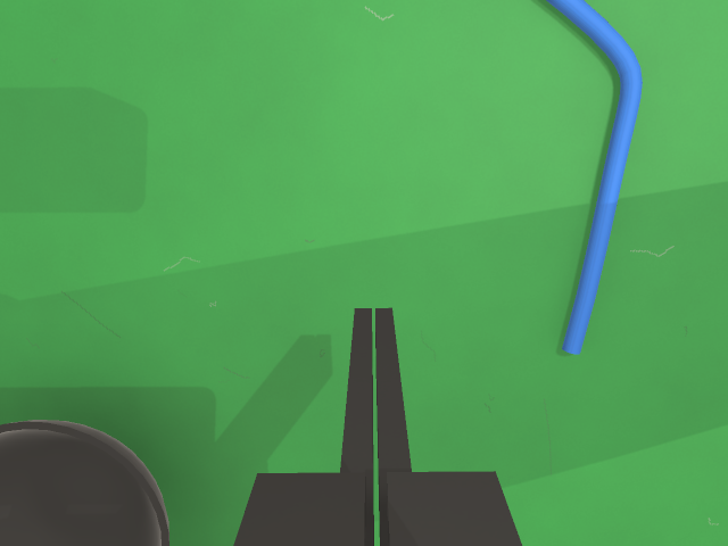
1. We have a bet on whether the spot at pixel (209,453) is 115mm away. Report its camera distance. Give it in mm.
225
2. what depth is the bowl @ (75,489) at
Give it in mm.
226
